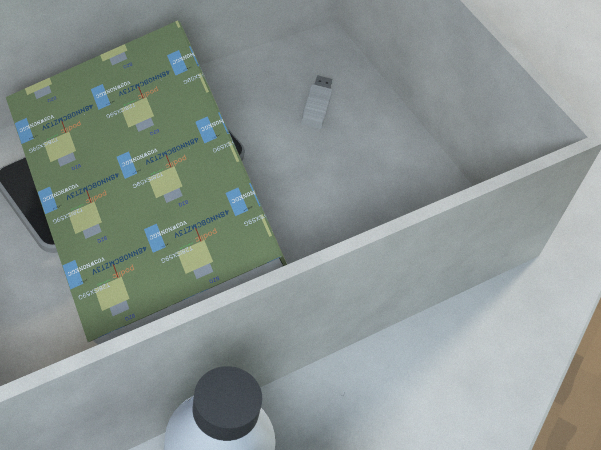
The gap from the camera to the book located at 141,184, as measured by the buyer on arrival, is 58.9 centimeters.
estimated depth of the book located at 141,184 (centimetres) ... 58.9
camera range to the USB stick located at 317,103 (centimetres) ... 74.5
